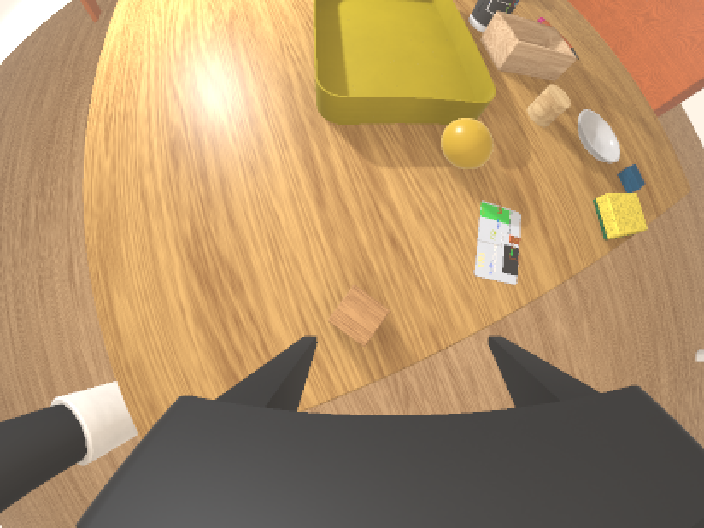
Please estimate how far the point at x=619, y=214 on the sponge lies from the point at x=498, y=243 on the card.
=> 208 mm
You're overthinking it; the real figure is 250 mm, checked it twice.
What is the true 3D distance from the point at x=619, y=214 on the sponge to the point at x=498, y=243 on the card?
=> 250 mm
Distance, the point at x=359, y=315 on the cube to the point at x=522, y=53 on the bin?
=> 502 mm
